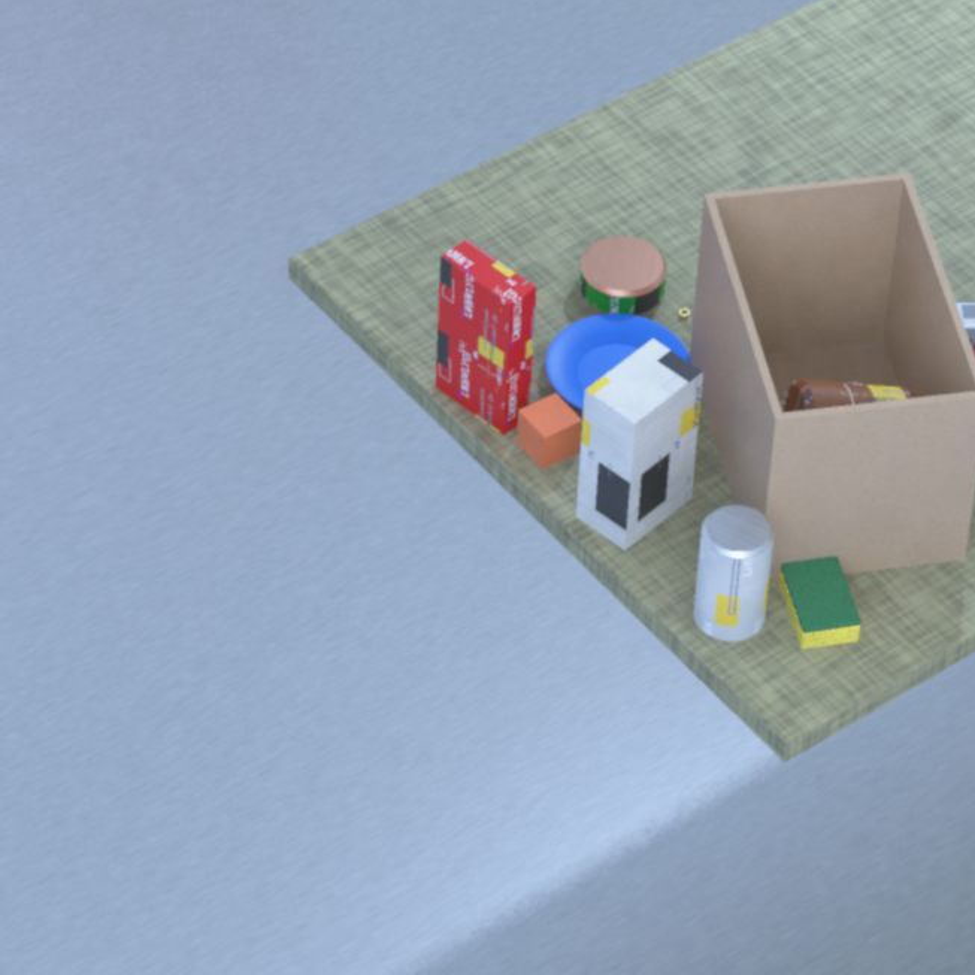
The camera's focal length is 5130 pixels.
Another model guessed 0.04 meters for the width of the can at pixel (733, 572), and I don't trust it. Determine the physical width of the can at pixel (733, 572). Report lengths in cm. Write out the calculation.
Distance from the camera ≈ 467.1 cm
Edges: (697, 570), (767, 576)
Size in the image = √((767 − 697)² + (576 − 570)²) = 70 px
Real size = distance from the camera × size in the image / focal length = 467.1 × 70 / 5130 = 6.4 cm
